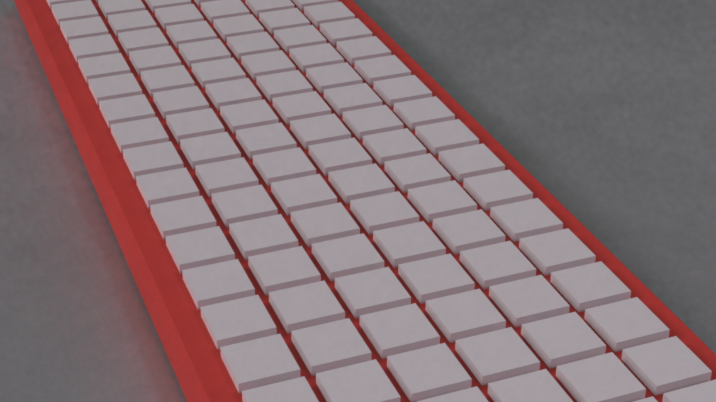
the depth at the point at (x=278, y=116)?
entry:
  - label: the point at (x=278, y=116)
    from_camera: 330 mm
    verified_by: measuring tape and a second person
330 mm
